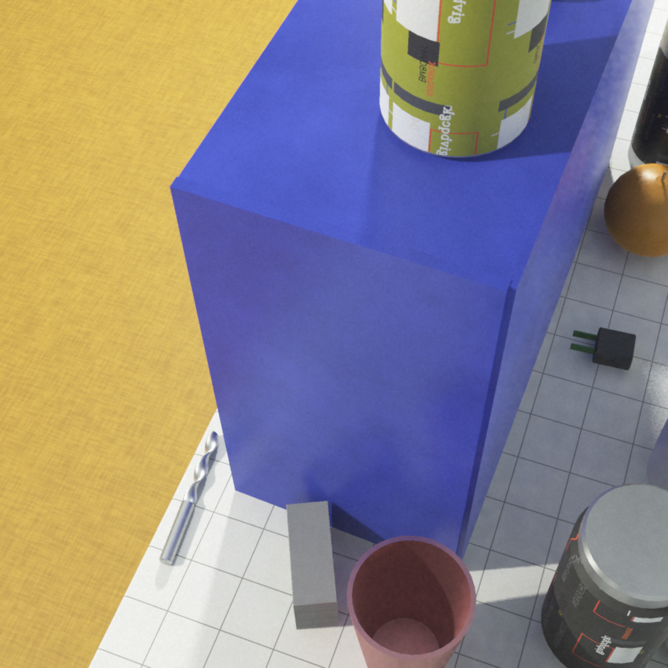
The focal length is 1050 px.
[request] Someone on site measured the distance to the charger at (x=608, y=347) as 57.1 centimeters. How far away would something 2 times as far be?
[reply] 114.2 centimeters
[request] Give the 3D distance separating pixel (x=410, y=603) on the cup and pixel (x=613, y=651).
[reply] 9.3 centimeters
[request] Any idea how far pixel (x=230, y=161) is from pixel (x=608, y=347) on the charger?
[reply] 28.9 centimeters
